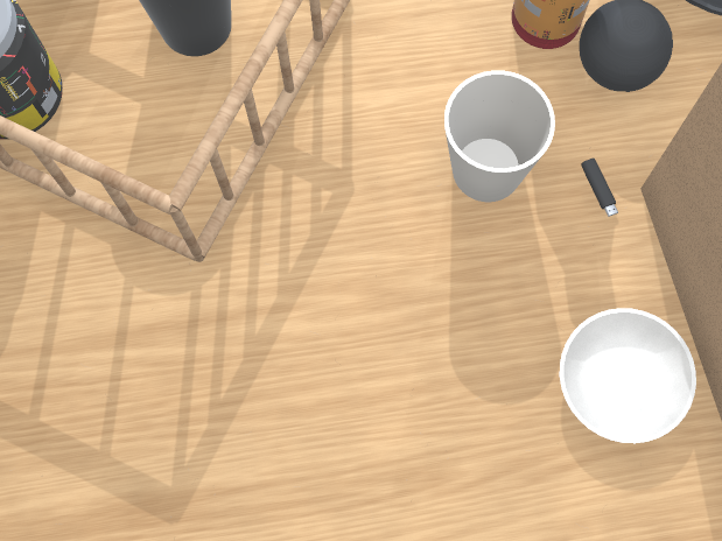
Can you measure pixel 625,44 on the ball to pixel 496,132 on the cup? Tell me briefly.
Around 10.9 cm, point to point.
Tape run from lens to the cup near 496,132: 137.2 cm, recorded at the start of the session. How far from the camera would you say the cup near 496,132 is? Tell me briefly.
137.2 cm from the camera.
